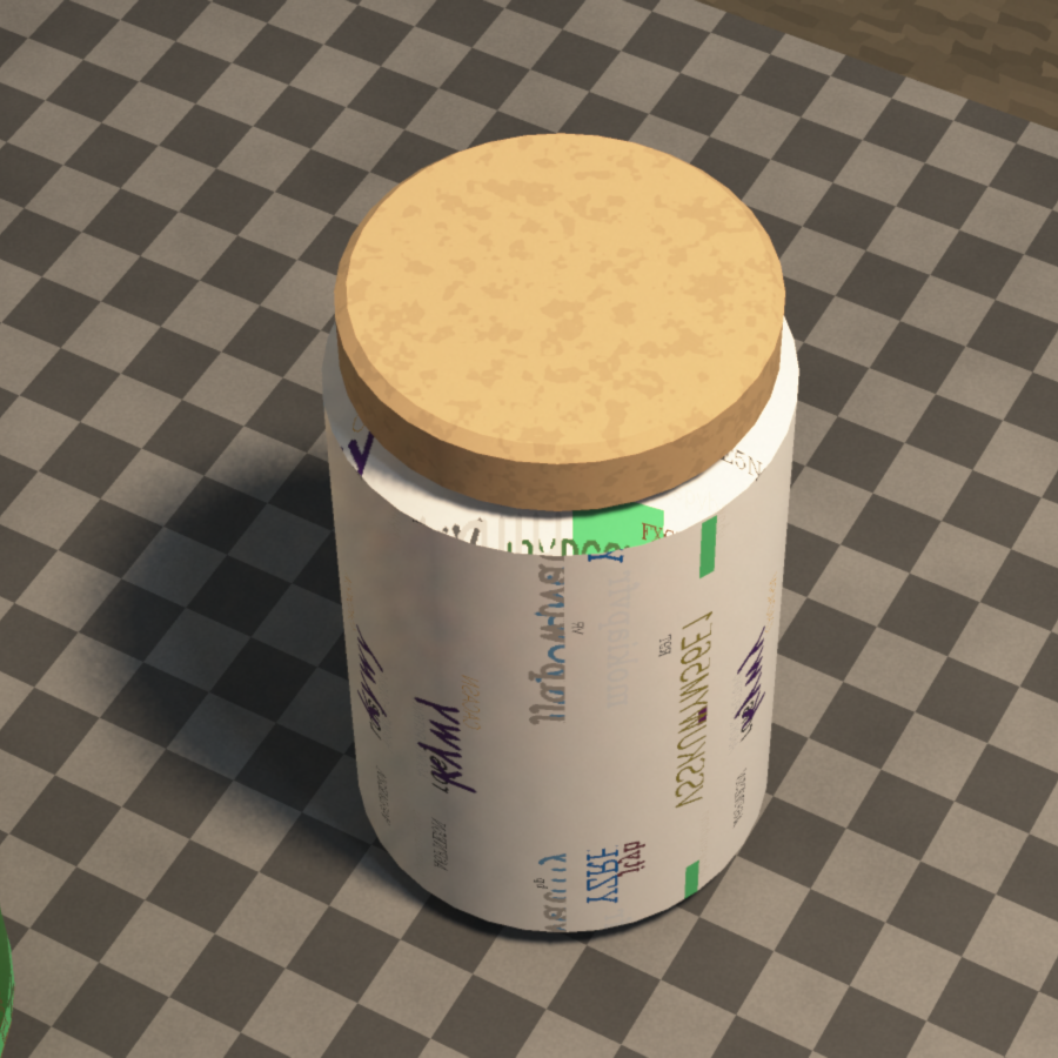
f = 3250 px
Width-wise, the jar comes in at 7.3cm.
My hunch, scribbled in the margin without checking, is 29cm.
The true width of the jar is 7.3cm.
